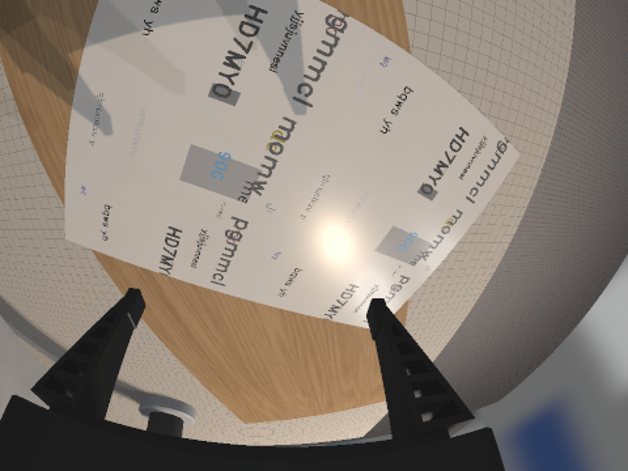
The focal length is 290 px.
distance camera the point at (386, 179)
18.2cm

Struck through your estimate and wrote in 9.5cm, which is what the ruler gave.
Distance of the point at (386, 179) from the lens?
9.5cm

